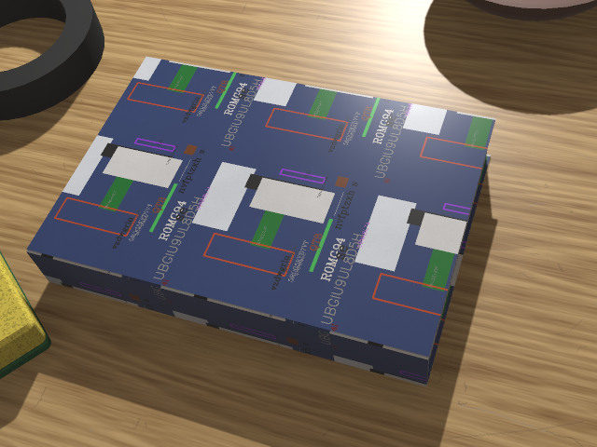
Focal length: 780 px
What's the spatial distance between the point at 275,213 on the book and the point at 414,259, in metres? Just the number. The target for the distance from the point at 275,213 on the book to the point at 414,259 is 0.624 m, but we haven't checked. 0.071
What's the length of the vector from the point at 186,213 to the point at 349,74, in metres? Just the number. 0.146
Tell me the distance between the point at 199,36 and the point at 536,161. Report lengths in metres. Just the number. 0.226
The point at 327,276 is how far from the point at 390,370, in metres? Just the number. 0.051
